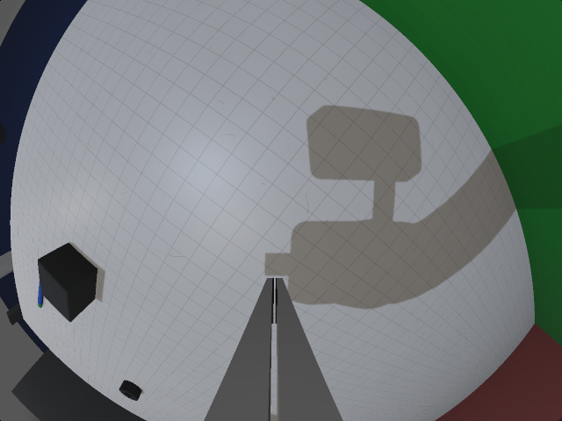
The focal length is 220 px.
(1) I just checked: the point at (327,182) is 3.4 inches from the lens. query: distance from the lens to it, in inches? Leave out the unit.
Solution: 3.4
